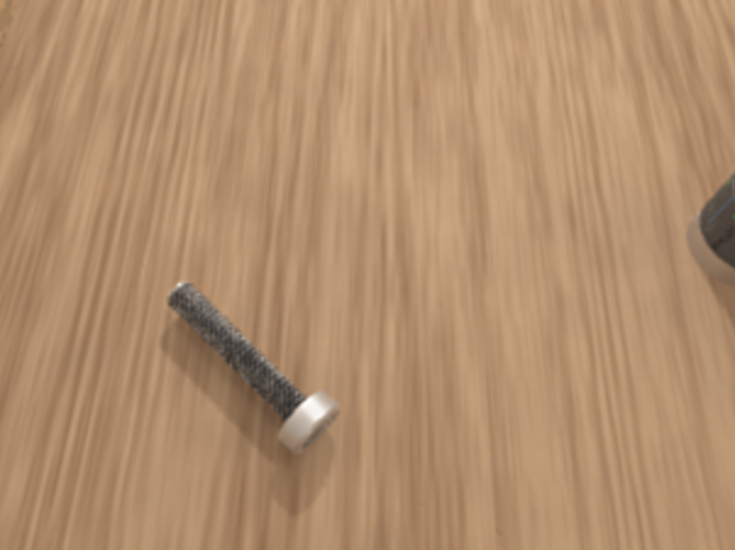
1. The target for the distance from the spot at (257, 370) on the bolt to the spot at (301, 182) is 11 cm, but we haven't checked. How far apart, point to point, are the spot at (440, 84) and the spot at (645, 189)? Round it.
Roughly 14 cm
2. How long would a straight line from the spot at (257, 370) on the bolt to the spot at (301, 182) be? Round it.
Roughly 13 cm
